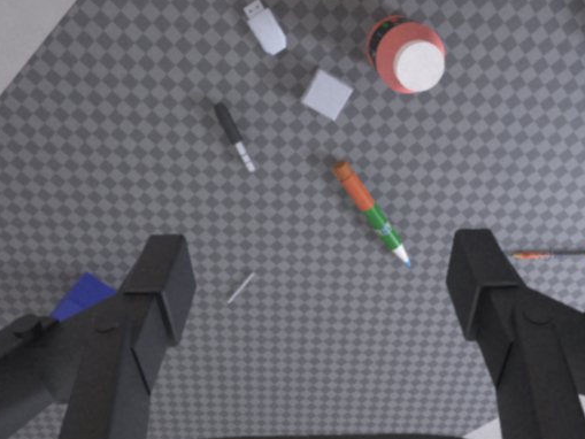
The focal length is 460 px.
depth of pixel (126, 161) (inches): 16.8
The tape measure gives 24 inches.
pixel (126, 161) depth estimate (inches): 24
